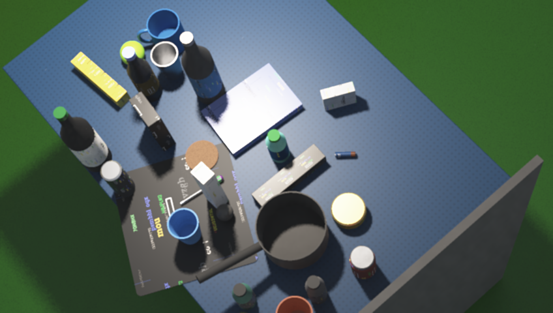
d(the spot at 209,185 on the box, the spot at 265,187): 18 cm
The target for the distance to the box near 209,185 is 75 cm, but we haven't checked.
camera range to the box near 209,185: 231 cm
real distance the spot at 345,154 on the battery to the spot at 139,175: 53 cm
